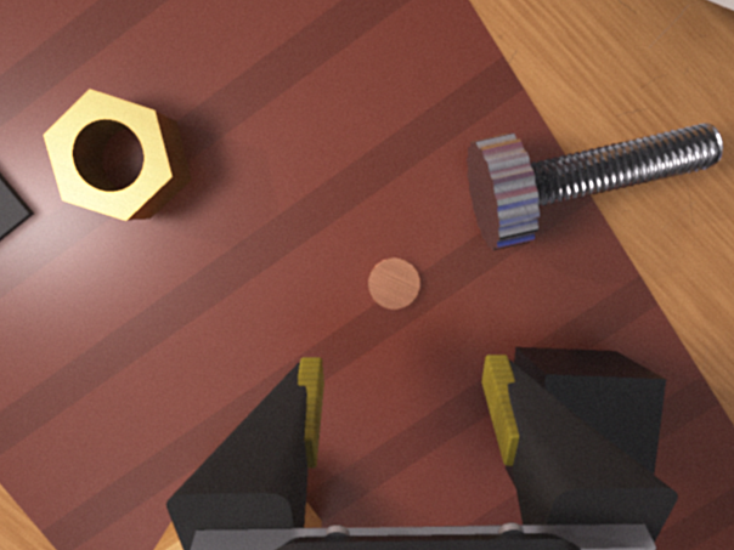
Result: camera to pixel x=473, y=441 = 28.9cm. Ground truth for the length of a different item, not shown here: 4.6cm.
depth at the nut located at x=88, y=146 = 25.2cm
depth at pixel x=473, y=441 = 28.9cm
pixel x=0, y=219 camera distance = 26.7cm
